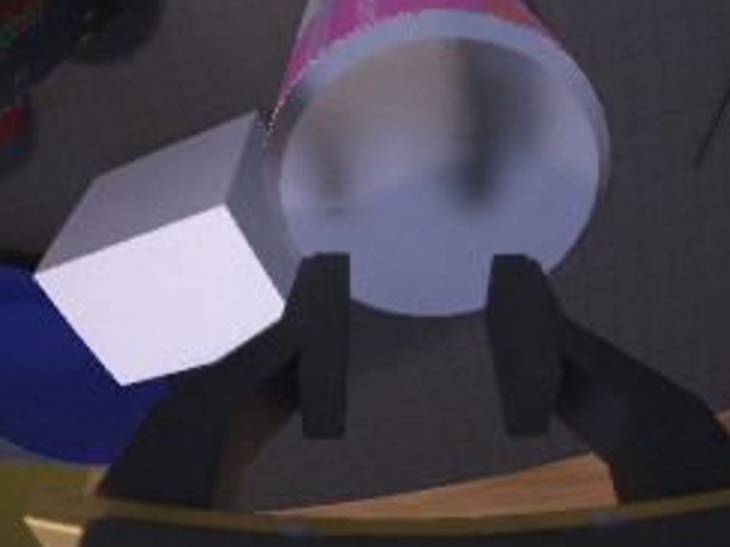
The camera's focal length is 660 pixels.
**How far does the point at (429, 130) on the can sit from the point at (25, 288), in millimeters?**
approximately 230 mm

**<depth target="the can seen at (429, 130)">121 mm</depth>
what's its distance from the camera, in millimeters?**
121 mm

